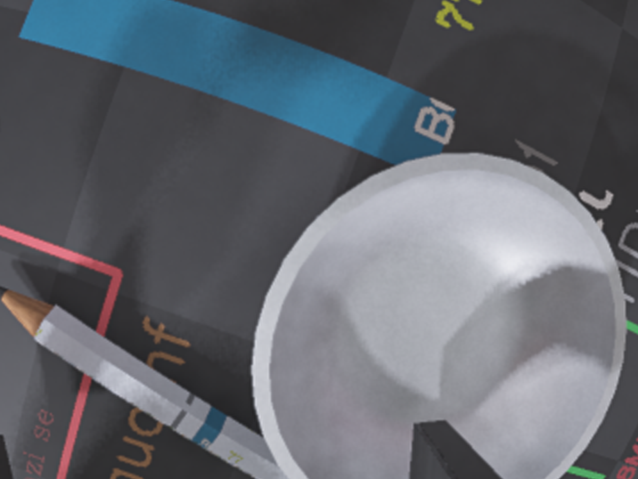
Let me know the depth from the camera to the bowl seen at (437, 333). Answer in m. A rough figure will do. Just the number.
0.12
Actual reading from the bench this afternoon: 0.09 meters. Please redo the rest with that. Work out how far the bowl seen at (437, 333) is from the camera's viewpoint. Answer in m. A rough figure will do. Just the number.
0.09
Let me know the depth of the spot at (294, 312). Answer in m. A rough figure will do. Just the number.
0.08
